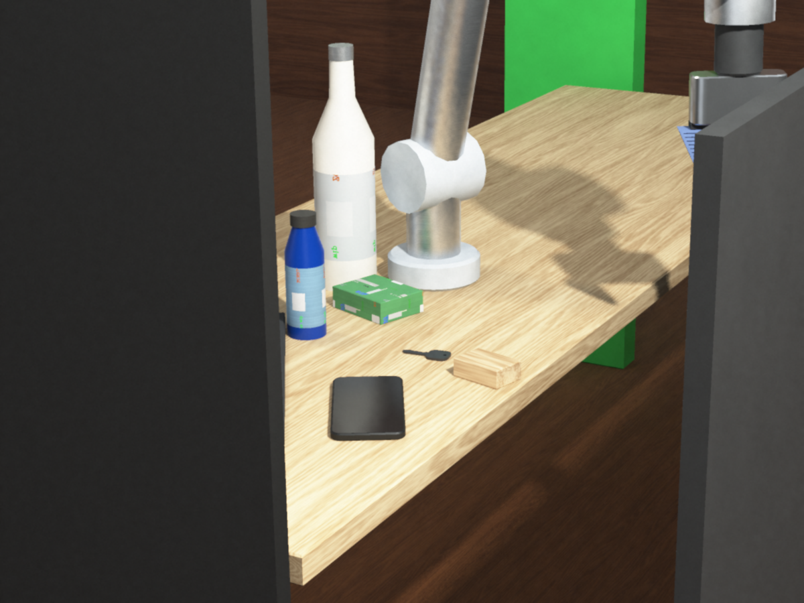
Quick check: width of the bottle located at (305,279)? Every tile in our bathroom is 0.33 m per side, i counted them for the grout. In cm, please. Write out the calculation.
Distance ≈ 187.4 cm
Opposite edges: (285, 275), (324, 274)
Apparent size = √((324 − 285)² + (275 − 274)²) = 39 px
Focal length ≈ 1650 px
Actual size = distance × apparent size / focal length = 187.4 × 39 / 1650 = 4.4 cm
